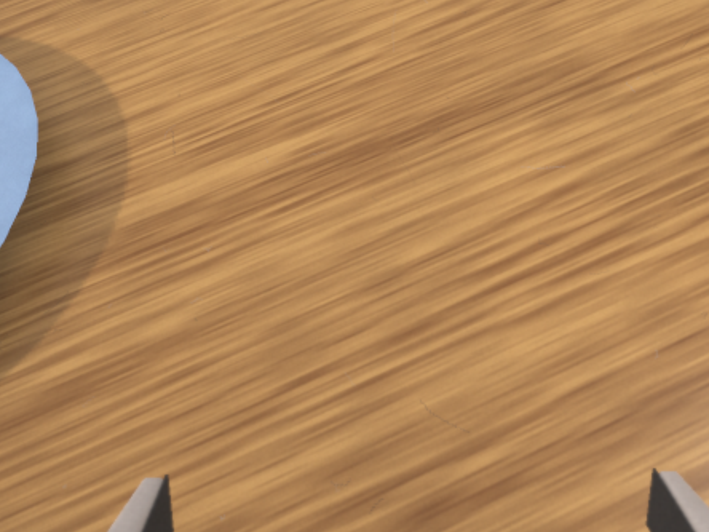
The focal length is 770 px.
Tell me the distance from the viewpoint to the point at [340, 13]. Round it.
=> 15 in
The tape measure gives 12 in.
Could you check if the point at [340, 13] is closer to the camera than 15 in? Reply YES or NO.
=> YES
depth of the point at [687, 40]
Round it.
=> 10 in
